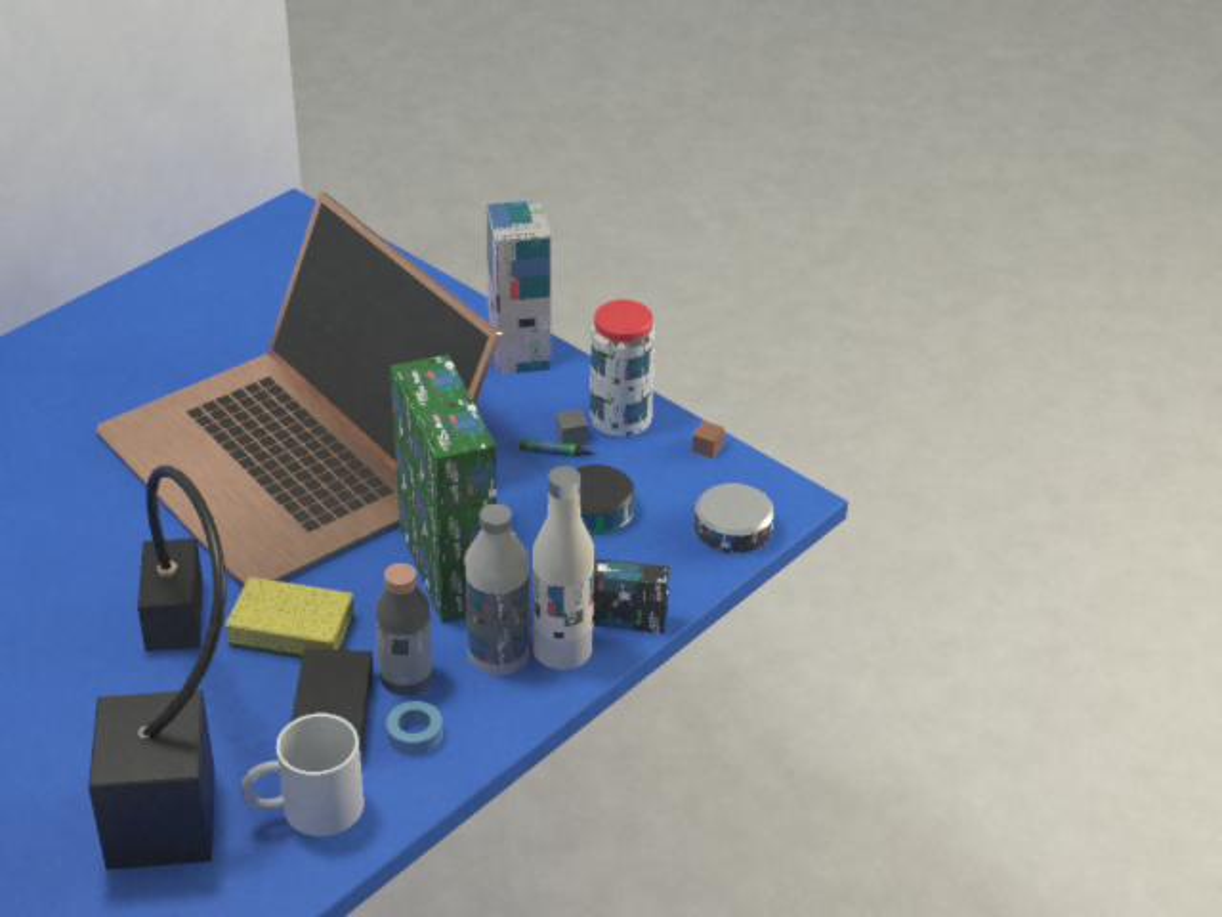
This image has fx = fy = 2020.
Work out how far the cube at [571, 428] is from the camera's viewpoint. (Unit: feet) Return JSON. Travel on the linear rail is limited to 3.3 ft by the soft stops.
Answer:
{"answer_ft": 7.6}
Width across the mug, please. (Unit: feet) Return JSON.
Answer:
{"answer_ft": 0.3}
